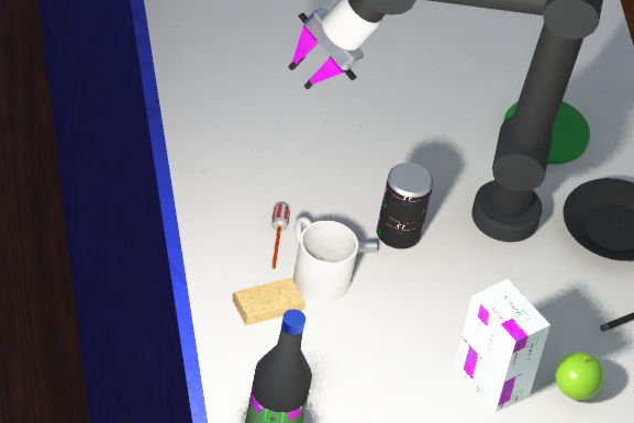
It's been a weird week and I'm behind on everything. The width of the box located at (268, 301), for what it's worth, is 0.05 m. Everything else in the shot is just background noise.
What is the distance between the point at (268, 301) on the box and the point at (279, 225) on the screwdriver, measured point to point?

around 0.15 m

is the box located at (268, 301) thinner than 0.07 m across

yes

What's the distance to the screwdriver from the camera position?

around 4.42 m

